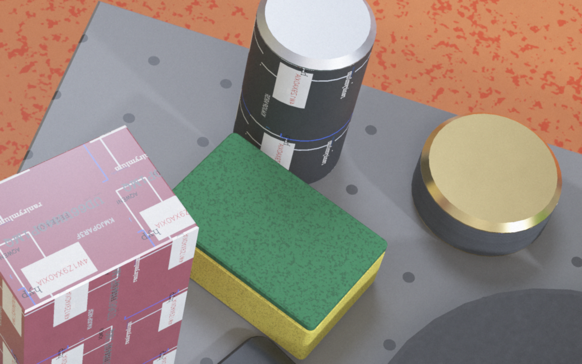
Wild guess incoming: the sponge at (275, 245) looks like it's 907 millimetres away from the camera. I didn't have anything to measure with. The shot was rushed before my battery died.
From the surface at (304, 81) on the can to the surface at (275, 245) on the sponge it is 92 millimetres.
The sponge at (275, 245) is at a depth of 885 millimetres.
